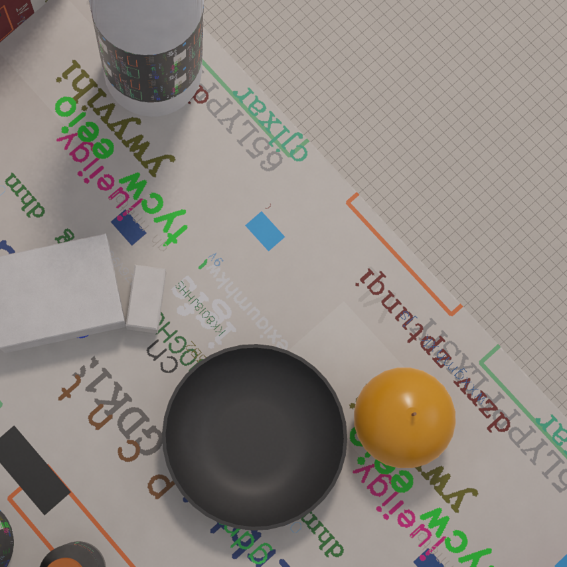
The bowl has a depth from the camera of 1043 mm.
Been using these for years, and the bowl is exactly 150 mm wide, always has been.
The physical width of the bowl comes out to 150 mm.
